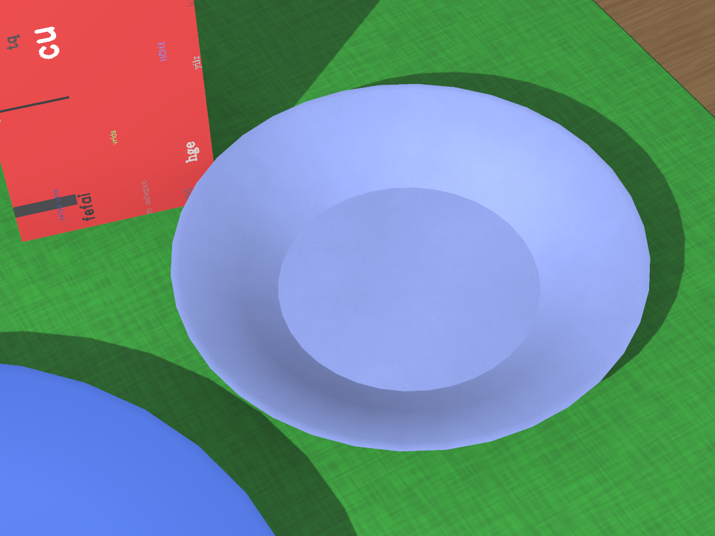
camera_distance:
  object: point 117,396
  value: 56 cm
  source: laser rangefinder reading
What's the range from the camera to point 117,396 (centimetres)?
56
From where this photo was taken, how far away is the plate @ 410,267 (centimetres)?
58.9
